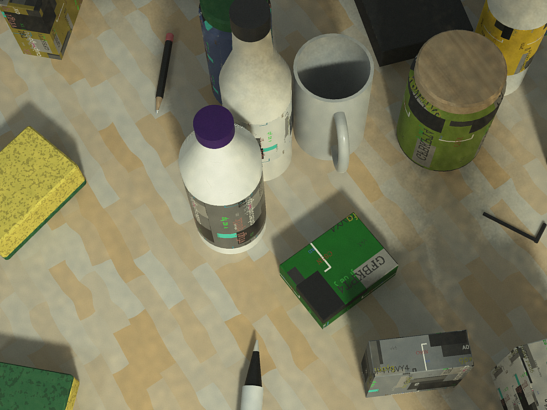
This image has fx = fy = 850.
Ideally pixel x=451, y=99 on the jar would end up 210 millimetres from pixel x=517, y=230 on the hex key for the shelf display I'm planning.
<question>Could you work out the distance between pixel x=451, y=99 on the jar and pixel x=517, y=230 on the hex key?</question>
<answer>About 160 millimetres.</answer>
